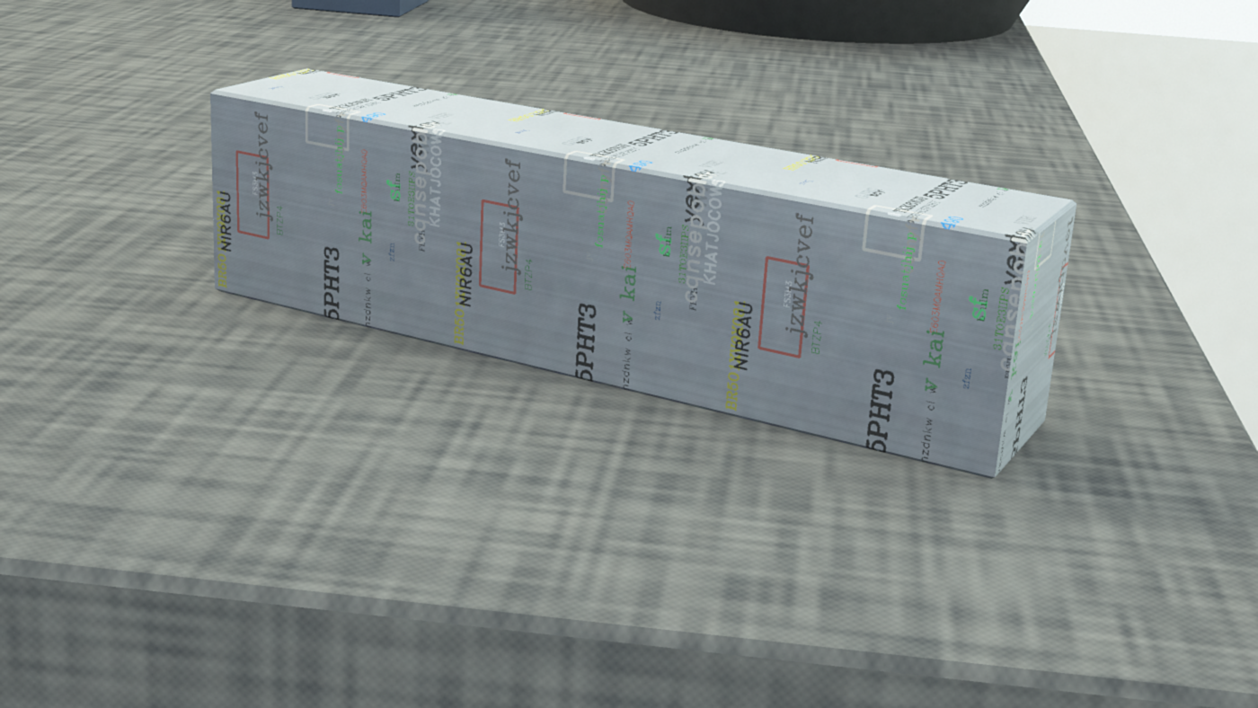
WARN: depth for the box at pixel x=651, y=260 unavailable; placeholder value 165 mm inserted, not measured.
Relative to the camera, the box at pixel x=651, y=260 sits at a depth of 362 mm.
